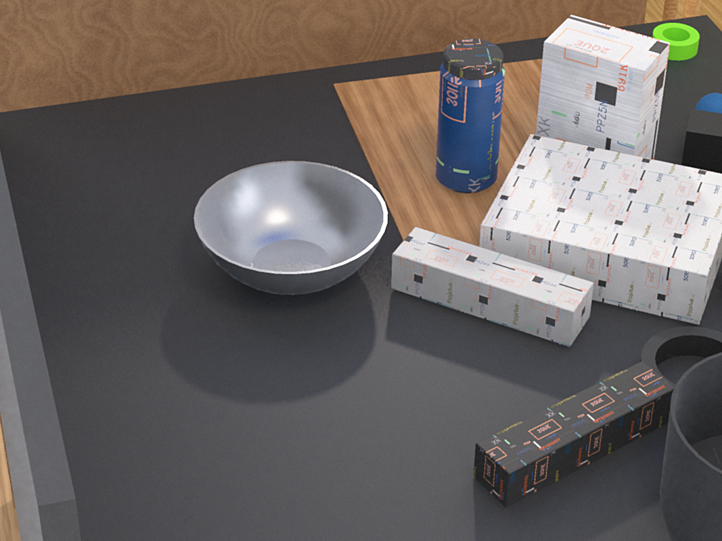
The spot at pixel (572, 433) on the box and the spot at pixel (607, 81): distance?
0.42 meters

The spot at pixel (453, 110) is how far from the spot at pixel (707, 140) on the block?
0.28 meters

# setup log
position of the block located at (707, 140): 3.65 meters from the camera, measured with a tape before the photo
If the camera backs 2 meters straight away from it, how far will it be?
5.65 meters

